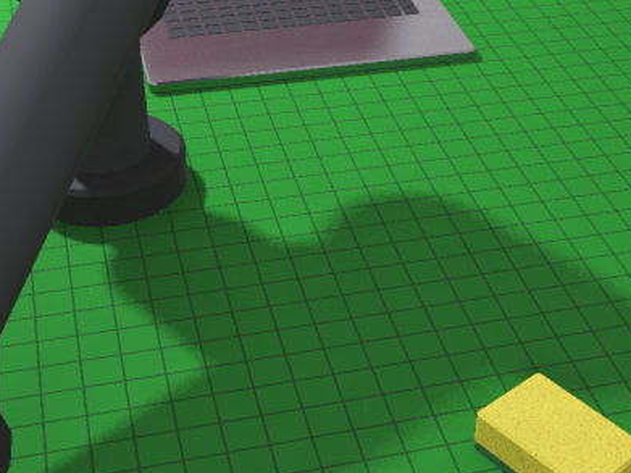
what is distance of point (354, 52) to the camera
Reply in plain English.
The camera sees point (354, 52) at a depth of 1166 mm.

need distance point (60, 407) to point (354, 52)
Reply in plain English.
Taking depth into account, point (60, 407) and point (354, 52) are 529 mm apart.

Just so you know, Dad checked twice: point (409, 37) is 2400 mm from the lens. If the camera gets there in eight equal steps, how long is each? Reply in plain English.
It works out to 300 mm.

